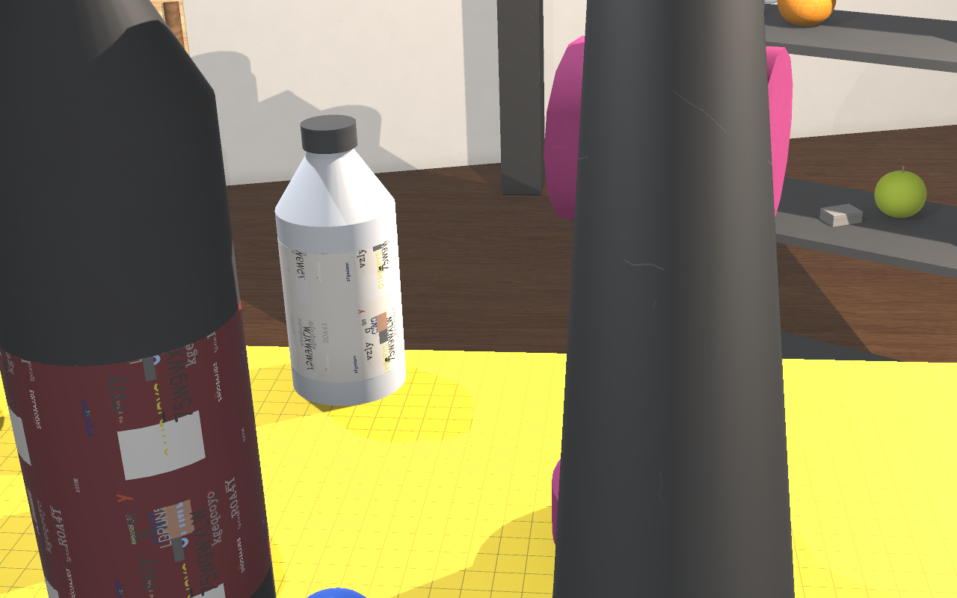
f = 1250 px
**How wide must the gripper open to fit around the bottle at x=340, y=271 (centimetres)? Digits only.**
6

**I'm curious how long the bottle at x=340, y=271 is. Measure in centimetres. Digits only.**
16

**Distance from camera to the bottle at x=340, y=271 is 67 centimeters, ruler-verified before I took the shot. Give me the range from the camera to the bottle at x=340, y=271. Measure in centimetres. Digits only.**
67

